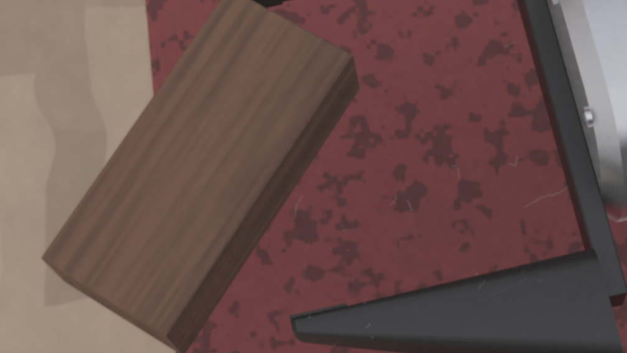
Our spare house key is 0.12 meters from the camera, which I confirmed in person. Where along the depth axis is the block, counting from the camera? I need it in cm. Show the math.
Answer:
Actual size ~ 8.8 cm
Edges: (110, 309), (298, 25)
Apparent size = sqrt((298 - 110)**2 + (309 - 25)**2) = 341 px
Focal length ~ 1480 px
Depth = focal length * actual size / apparent size = 1480 * 8.8 / 341 = 38.2 cm
